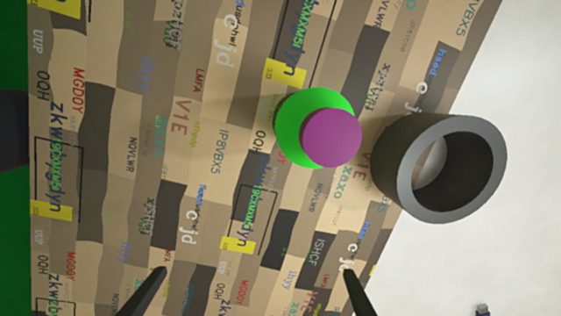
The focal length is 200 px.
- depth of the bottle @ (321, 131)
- approx. 100 mm
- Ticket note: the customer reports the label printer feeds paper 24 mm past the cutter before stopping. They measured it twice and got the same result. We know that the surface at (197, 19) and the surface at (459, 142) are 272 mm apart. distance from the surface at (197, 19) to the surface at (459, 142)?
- 272 mm
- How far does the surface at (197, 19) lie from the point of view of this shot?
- approx. 175 mm
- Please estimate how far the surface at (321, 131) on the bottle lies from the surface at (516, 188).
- approx. 307 mm
